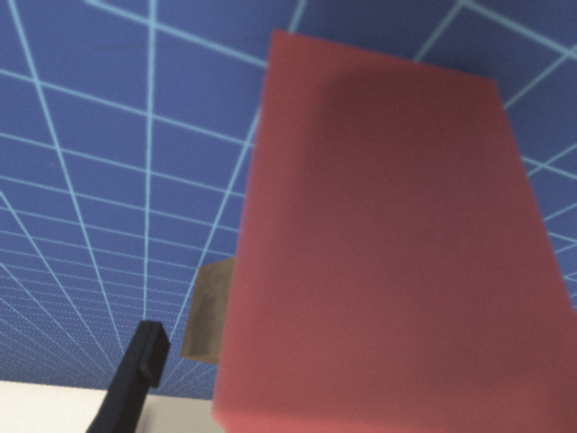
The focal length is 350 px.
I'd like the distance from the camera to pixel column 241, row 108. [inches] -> Depth: 2.8 inches.
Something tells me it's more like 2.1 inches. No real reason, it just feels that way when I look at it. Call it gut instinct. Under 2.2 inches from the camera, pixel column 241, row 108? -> no
